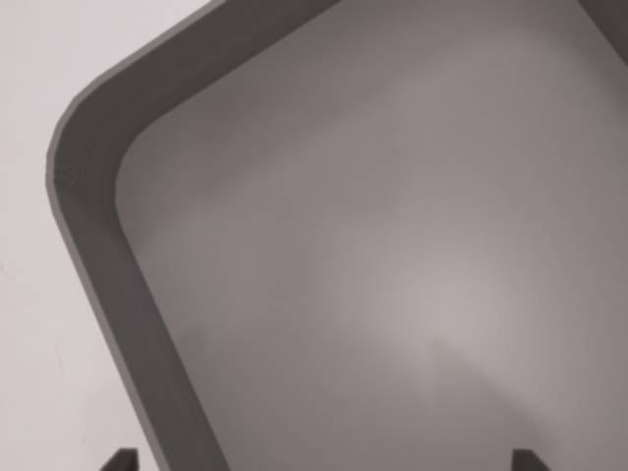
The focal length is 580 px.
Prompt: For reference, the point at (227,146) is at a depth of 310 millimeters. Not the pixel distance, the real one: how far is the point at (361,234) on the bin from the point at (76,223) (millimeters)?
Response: 136 millimeters

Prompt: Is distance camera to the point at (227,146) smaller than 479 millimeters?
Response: yes

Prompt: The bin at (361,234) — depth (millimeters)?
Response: 286 millimeters.

